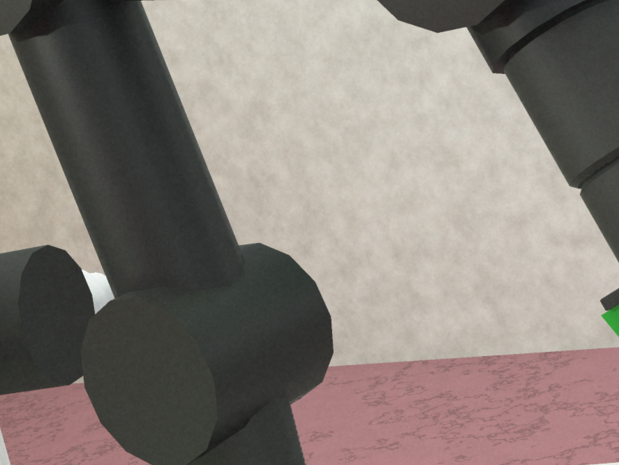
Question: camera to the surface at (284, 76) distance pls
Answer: ~175.8 in

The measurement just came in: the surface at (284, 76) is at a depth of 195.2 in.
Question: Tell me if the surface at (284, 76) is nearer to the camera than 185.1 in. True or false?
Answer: False

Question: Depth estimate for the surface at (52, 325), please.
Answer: ~57.1 in

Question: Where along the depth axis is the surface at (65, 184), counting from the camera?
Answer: ~219 in

